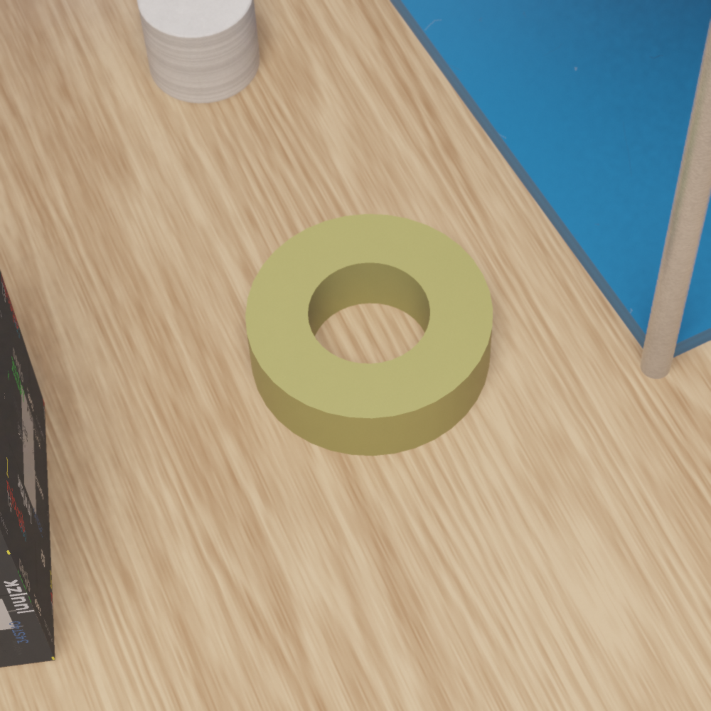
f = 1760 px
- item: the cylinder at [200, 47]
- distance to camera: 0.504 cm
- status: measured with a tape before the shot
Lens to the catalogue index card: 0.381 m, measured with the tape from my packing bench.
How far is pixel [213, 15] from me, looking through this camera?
Maybe 0.505 m.
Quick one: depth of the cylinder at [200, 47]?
It looks closer to 0.504 m, so I'd double-check that 0.504 cm.
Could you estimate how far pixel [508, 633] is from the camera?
0.429 m from the camera.
